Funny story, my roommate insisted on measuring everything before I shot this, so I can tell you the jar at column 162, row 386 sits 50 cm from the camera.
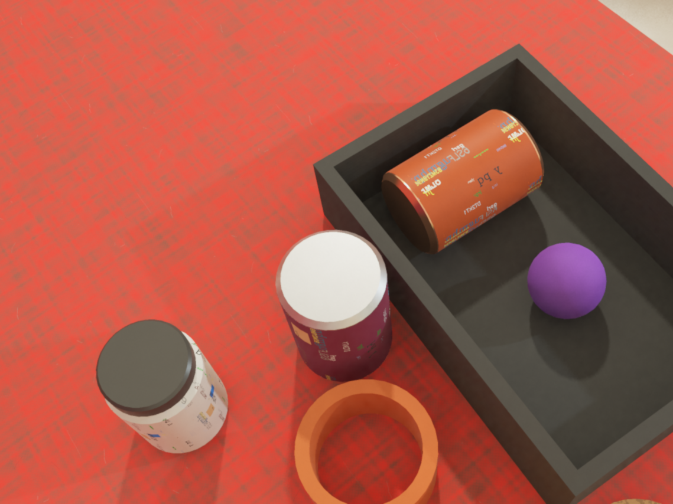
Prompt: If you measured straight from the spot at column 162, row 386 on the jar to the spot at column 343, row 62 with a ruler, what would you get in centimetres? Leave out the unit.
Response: 37.6

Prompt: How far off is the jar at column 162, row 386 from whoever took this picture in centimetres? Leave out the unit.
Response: 50

